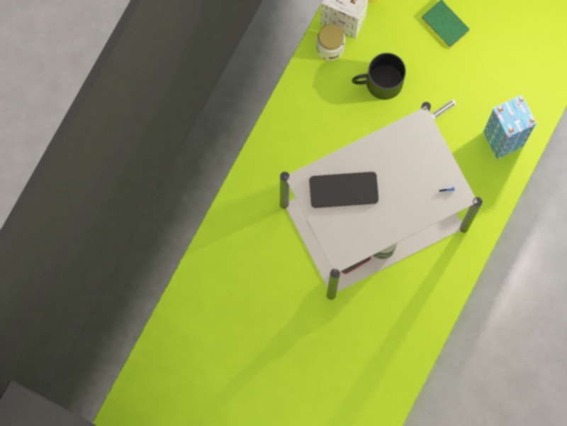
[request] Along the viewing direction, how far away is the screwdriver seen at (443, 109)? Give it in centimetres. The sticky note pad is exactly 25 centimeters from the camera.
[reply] 440 centimeters.
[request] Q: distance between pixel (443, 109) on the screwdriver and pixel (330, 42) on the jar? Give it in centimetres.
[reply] 30 centimeters.
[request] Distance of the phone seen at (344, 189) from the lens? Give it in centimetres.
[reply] 406 centimeters.
